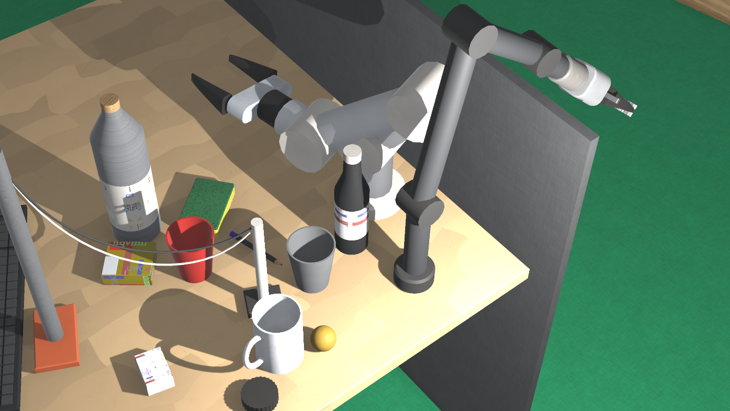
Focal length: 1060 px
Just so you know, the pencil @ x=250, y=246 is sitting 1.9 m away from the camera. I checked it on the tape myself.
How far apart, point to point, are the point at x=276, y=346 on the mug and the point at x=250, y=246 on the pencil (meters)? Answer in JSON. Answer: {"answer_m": 0.3}
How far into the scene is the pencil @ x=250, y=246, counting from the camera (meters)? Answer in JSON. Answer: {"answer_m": 1.9}
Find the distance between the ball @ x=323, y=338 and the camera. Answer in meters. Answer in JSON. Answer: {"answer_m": 1.7}
